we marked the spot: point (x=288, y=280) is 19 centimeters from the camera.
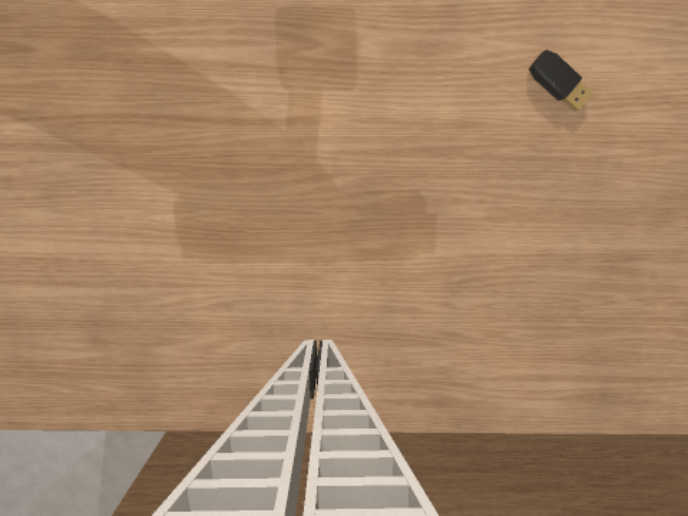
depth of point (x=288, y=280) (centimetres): 19
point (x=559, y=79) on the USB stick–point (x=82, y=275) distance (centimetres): 24.4
